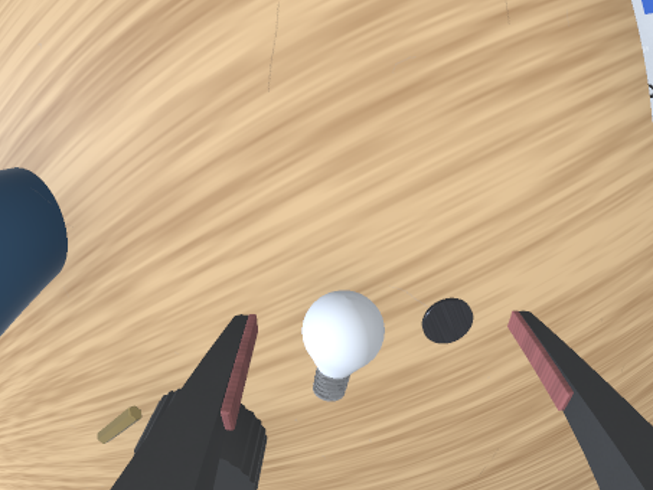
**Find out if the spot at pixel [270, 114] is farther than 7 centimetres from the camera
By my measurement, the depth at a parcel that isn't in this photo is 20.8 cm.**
yes

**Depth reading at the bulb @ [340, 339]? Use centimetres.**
About 10.1 centimetres.

